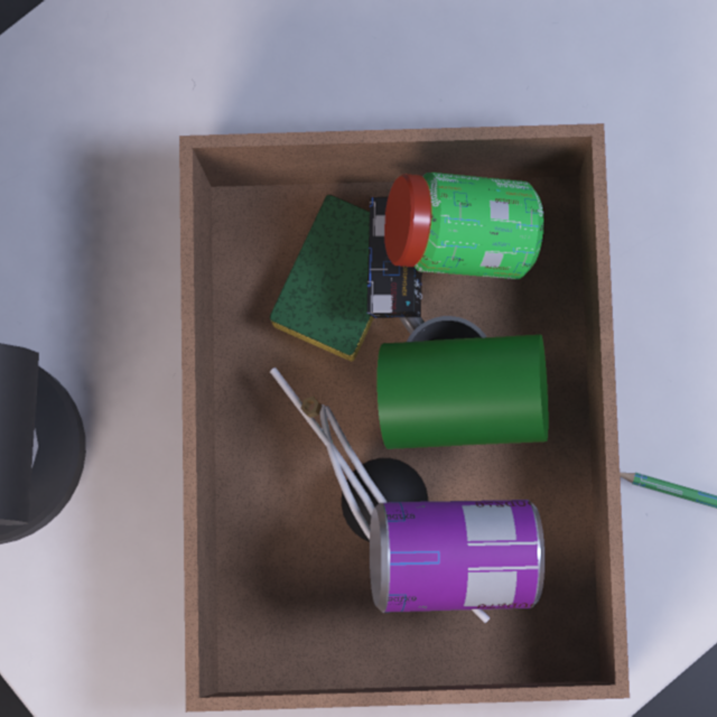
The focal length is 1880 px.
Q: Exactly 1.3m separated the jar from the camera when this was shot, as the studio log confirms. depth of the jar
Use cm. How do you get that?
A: Depth ~ 130.0 cm (given)
No estimate is needed, so the answer is 130.0 cm.
